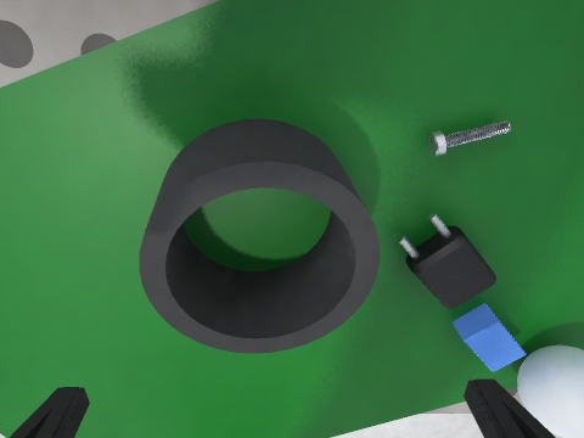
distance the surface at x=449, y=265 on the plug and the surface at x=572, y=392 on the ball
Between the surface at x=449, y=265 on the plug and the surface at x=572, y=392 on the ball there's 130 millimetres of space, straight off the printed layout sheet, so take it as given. 130 millimetres
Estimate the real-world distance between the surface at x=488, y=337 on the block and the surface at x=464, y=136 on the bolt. 146 millimetres
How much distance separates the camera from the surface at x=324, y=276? 211 millimetres
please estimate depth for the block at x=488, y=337 269 millimetres
